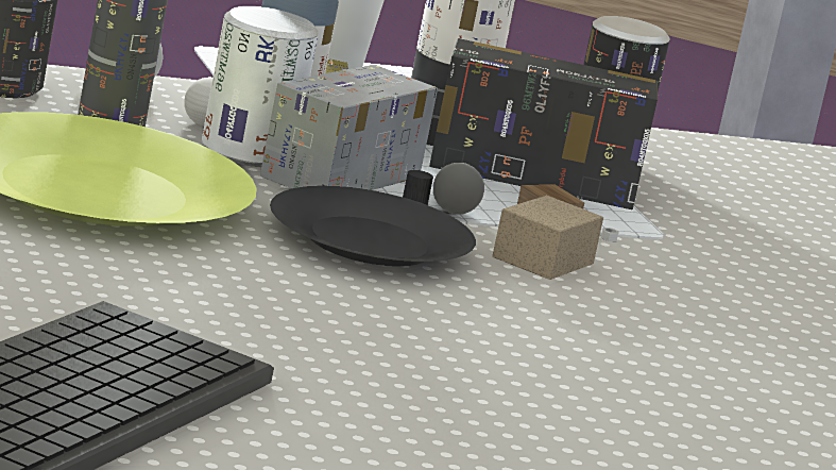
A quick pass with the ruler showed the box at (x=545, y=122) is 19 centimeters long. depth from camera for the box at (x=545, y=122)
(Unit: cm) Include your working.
True size = 19.0 cm, as given
Opposite edges: (442, 102), (646, 145)
Size in the image = √((646 − 442)² + (145 − 102)²) = 208 px
Focal length ≈ 2810 px
Depth = focal length × true size / size in the image = 2810 × 19.0 / 208 = 256.7 cm
